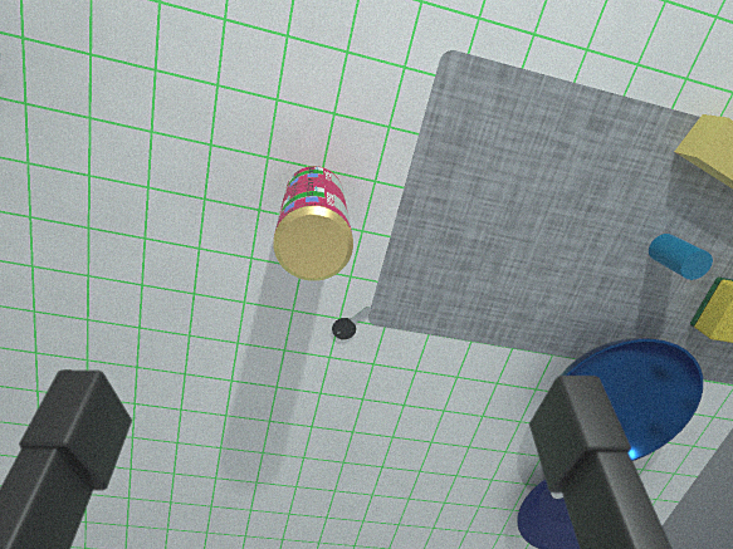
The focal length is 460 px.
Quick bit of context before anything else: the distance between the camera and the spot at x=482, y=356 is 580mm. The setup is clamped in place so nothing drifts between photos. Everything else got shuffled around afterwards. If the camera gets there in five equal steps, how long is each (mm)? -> 116
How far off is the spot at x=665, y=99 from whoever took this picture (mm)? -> 468
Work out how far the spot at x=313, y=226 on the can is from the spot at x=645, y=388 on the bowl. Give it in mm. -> 533
